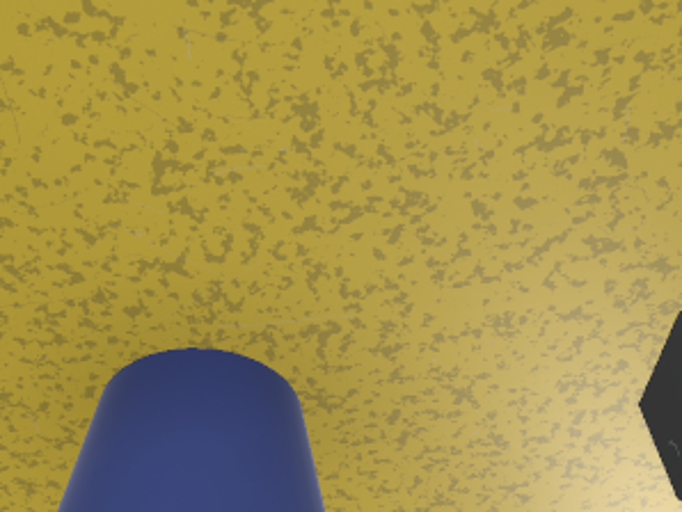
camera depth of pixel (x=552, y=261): 23.3 centimetres.
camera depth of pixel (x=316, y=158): 20.7 centimetres.
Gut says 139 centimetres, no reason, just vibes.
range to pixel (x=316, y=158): 20.7 centimetres.
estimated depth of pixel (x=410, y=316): 24.4 centimetres.
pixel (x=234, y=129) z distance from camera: 20 centimetres.
